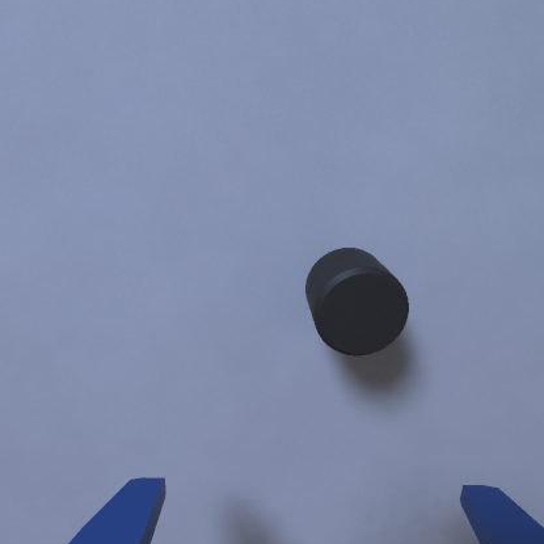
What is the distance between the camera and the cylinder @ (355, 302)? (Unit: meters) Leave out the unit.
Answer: 0.1
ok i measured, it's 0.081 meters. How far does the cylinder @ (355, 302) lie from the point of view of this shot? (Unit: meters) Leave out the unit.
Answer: 0.081
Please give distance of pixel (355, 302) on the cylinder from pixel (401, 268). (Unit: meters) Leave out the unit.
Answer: 0.023
